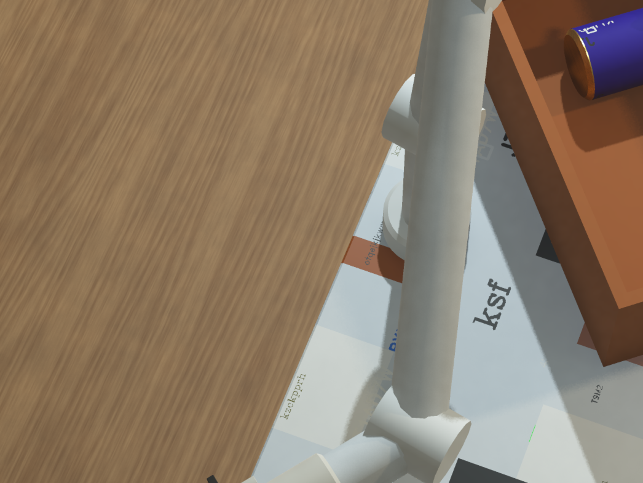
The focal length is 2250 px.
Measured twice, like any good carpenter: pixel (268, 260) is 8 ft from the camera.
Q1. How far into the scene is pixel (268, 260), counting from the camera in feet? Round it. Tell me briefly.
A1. 8 ft from the camera.

